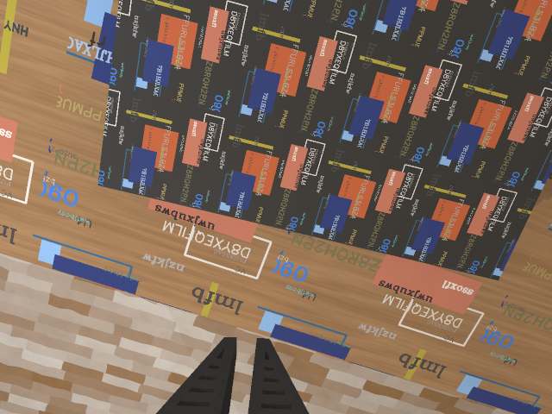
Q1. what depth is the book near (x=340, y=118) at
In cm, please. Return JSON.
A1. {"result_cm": 21.4}

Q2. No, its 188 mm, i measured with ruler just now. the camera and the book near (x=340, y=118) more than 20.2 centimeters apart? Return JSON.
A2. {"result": false}

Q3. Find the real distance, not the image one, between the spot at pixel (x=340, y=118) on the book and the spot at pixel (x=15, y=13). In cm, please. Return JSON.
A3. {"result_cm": 16.4}

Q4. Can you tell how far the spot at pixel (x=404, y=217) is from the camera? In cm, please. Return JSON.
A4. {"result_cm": 20.3}

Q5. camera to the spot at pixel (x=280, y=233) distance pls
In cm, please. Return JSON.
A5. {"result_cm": 23.5}

